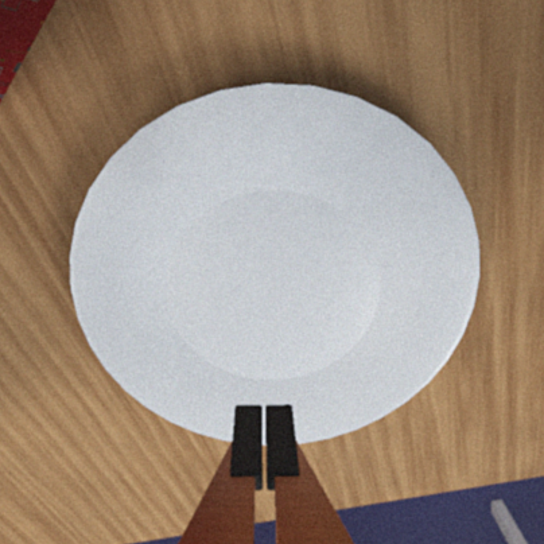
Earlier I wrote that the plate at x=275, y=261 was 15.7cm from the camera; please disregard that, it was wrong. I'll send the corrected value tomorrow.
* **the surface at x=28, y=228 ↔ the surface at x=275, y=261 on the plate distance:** 15.1cm.
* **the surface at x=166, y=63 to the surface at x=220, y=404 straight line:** 21.7cm.
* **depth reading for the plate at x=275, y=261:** 23.2cm.
